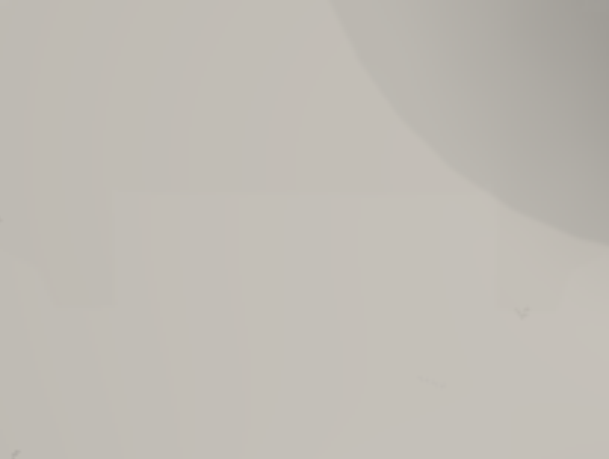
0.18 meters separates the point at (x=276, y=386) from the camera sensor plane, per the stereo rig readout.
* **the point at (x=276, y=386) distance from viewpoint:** 0.18 meters
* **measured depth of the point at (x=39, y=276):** 0.18 meters
